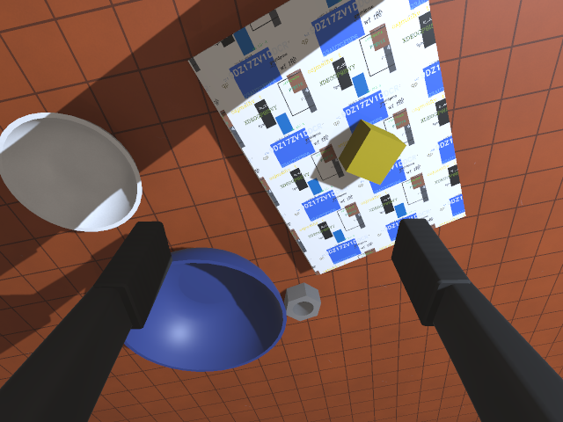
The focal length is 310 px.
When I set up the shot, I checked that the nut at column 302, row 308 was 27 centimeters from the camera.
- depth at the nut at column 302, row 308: 27 centimeters
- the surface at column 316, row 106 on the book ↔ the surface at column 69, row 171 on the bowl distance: 15.5 centimeters
